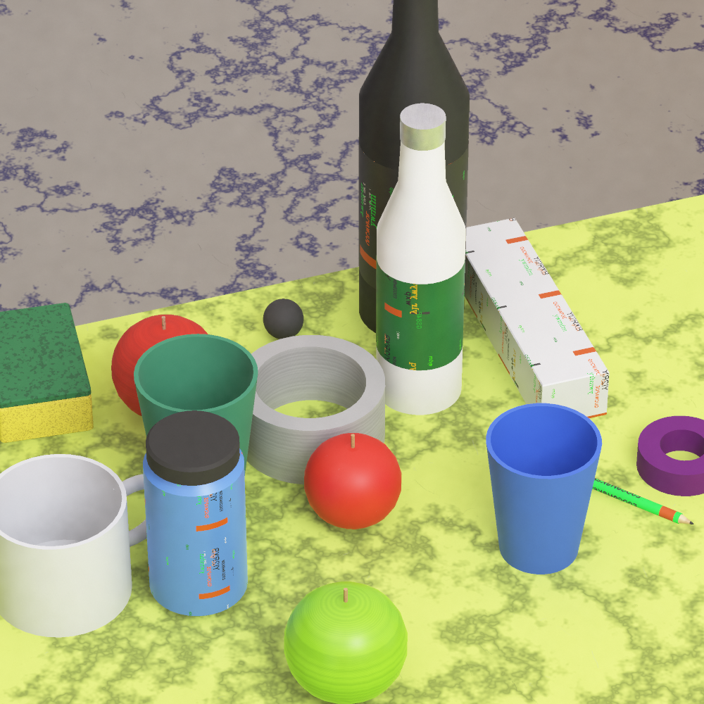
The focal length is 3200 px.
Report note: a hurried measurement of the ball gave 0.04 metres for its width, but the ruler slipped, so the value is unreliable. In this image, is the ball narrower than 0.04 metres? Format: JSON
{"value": true}

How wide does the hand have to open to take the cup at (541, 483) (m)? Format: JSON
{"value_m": 0.07}

